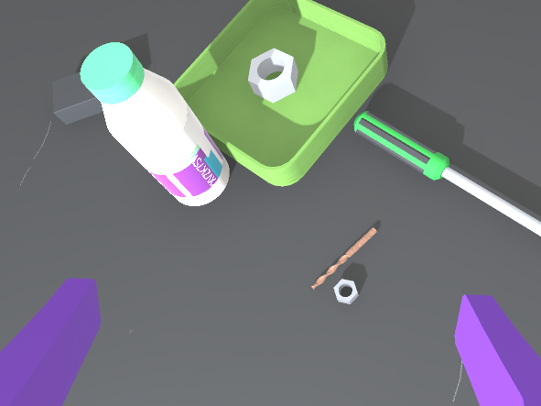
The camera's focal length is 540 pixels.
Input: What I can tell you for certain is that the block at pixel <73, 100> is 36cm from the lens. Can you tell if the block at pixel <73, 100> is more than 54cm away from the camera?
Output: no
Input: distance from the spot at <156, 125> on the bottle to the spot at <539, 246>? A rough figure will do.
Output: It comes to 19cm.
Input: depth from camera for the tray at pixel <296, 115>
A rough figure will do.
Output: It's 32cm away.
